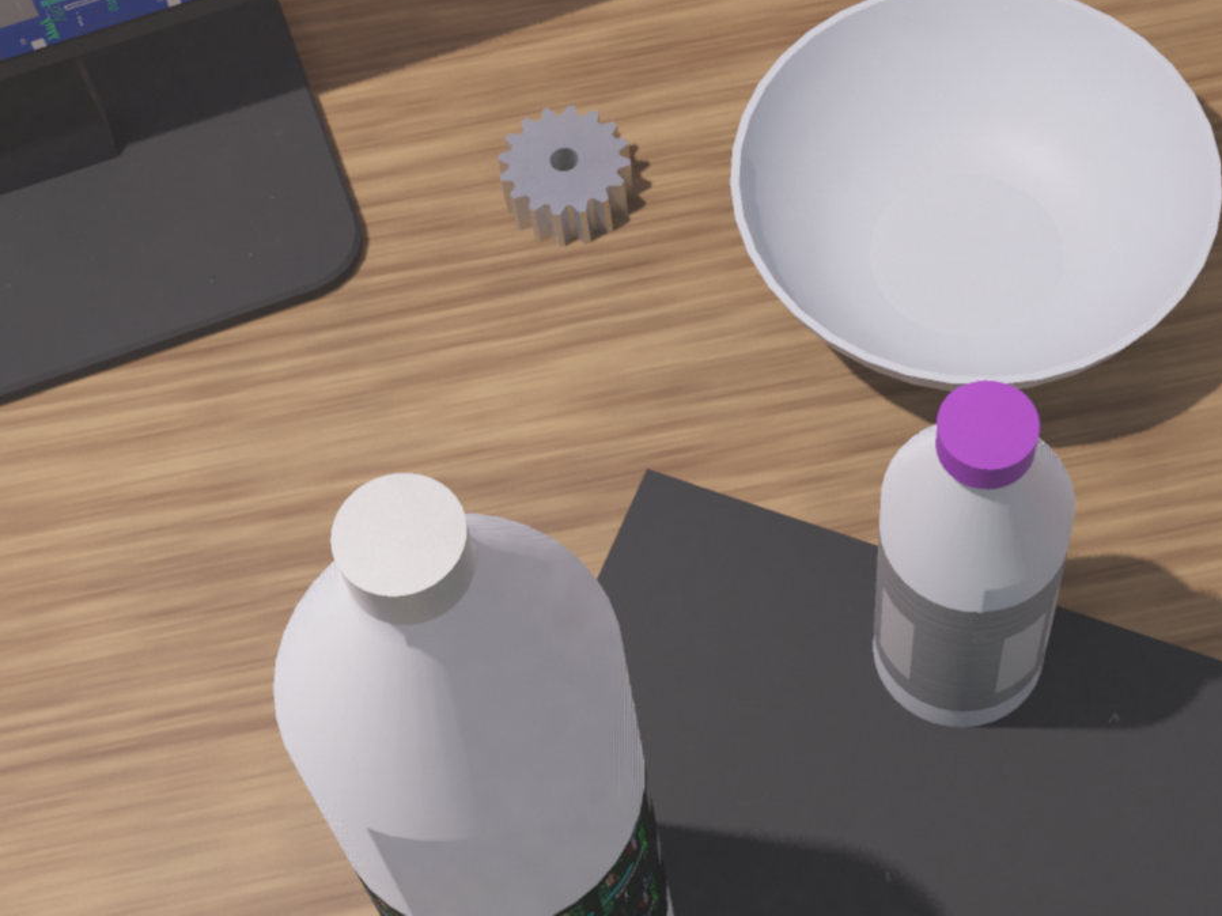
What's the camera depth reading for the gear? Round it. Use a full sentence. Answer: The distance from the camera to the gear is 90 centimeters.
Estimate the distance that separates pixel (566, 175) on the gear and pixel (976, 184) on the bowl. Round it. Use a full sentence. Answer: Taking depth into account, pixel (566, 175) on the gear and pixel (976, 184) on the bowl are 16 centimeters apart.
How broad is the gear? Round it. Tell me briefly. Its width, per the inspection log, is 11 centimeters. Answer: The gear has a width of 11 centimeters.
